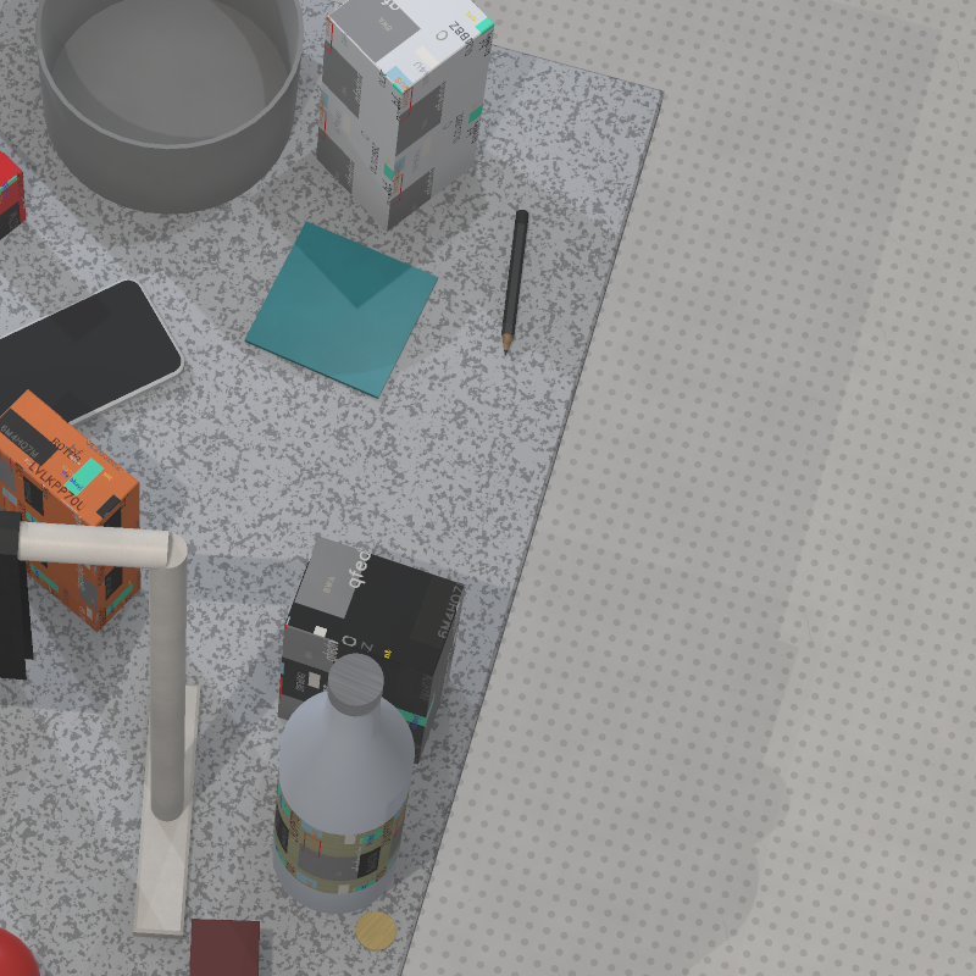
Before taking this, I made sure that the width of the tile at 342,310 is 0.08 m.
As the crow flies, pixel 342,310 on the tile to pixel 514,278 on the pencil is 0.1 m.
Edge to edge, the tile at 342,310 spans 0.08 m.
